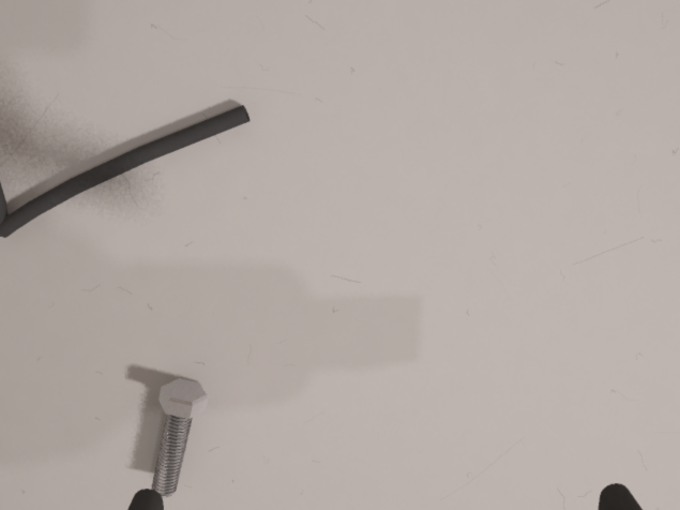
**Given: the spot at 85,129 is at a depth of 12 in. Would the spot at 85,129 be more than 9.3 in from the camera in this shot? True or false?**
true

